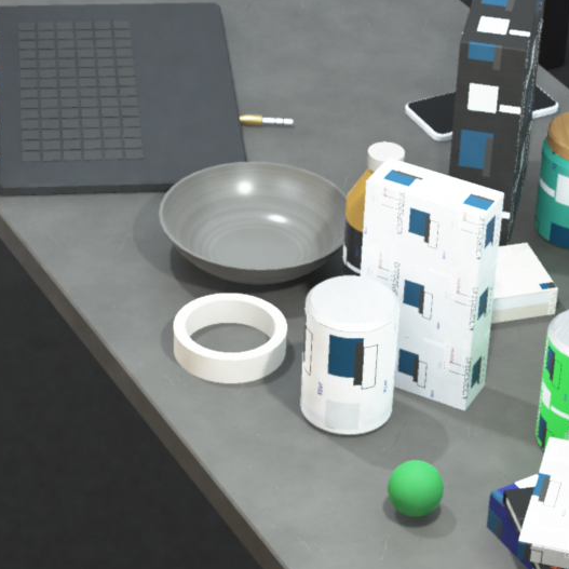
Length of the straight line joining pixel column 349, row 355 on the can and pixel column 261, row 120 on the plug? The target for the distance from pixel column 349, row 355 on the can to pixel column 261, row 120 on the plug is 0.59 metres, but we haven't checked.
0.49 metres

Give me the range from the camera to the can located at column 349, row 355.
1.89 metres

